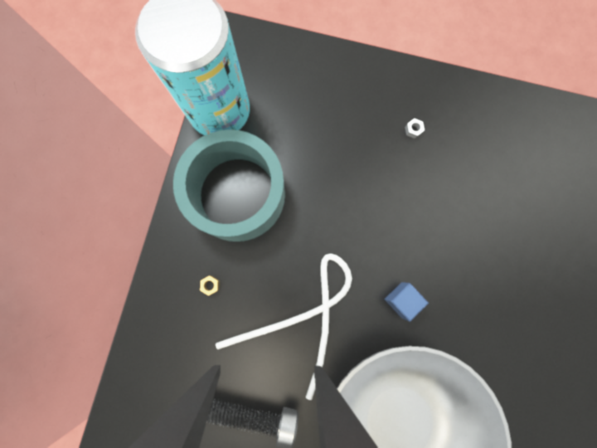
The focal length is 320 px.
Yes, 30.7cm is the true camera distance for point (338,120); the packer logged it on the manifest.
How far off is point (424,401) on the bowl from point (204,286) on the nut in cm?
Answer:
20.8
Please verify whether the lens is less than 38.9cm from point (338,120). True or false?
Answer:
True.
